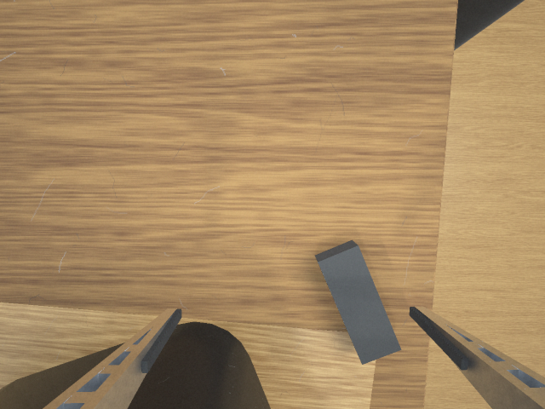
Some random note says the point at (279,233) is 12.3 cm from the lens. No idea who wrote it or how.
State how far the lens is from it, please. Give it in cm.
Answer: 14.8
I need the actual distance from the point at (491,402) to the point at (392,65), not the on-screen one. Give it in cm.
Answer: 14.6
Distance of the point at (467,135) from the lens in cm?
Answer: 84
